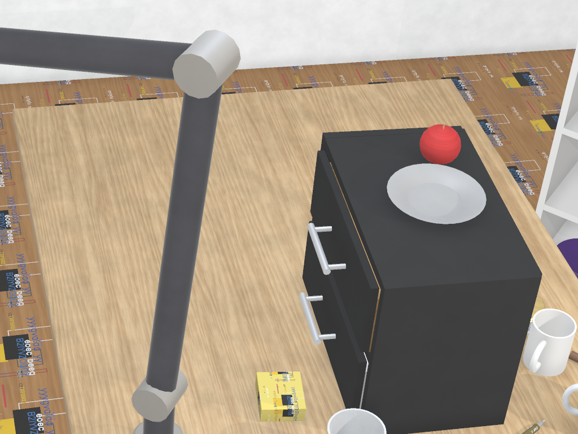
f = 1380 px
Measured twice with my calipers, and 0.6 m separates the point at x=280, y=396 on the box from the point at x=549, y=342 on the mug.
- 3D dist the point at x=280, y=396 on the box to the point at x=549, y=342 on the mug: 0.6 m
